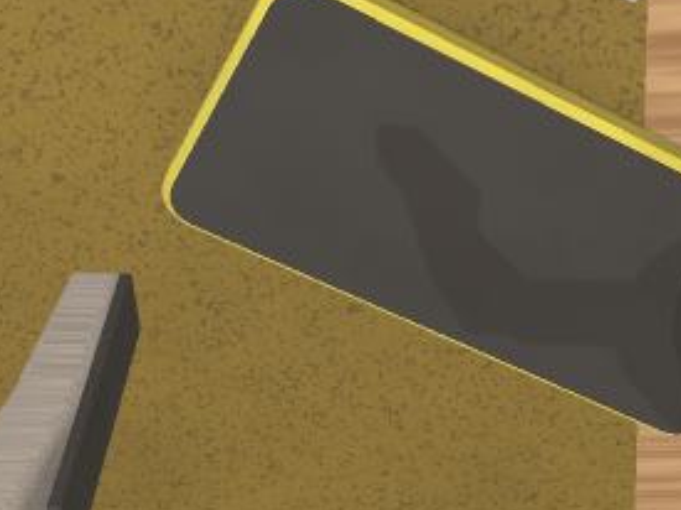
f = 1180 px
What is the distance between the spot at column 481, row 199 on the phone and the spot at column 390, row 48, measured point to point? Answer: 42 mm.
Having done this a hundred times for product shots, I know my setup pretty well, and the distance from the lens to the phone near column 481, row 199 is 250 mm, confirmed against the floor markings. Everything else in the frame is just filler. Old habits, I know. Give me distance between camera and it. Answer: 250 mm.
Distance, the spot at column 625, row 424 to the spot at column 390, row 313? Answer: 73 mm.
